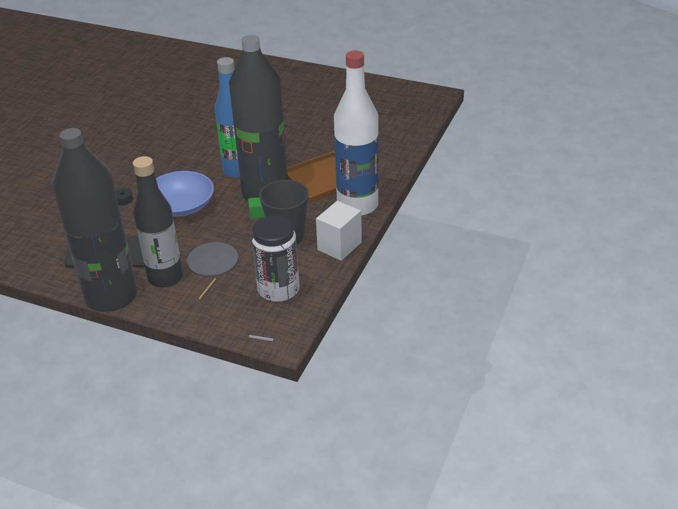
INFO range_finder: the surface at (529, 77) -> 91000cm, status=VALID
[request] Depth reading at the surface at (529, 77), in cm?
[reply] Roughly 331cm. The 91000cm figure must have the wrong number or unit.
